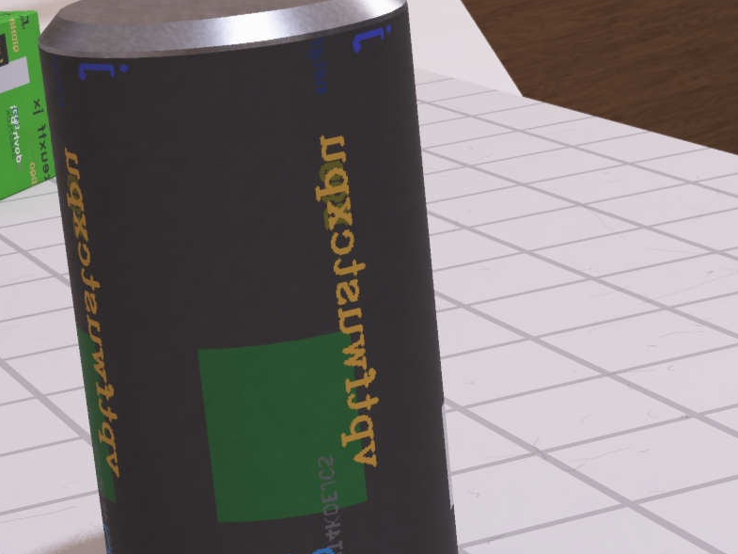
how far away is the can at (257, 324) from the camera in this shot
Depth: 40 centimeters.
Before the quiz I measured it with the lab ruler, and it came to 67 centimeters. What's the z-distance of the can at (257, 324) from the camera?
Using the given value, 67 centimeters.
